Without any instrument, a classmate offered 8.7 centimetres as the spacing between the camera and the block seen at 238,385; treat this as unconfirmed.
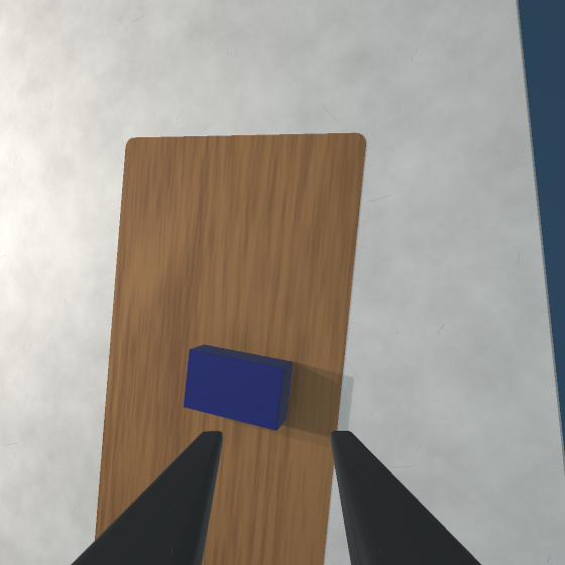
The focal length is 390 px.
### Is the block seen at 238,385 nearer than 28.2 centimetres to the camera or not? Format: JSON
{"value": false}

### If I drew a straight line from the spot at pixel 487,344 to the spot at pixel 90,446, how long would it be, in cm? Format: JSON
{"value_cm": 44.4}

